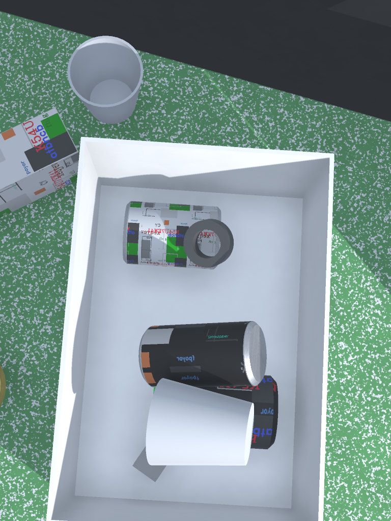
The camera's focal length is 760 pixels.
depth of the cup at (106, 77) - 95.5cm
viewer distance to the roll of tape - 83.8cm
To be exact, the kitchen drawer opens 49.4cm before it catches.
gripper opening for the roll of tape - 5.6cm
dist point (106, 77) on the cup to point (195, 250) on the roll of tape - 27.2cm
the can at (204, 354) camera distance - 76.1cm
